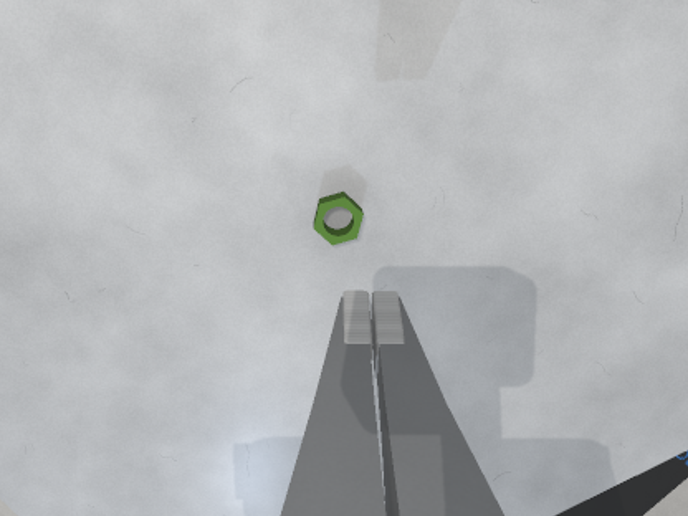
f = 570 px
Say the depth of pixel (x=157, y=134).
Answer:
195 millimetres
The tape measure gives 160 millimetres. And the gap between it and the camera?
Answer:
160 millimetres
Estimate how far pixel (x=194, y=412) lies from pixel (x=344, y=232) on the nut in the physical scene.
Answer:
83 millimetres
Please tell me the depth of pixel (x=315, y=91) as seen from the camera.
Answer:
158 millimetres
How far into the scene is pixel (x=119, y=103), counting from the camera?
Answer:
156 millimetres
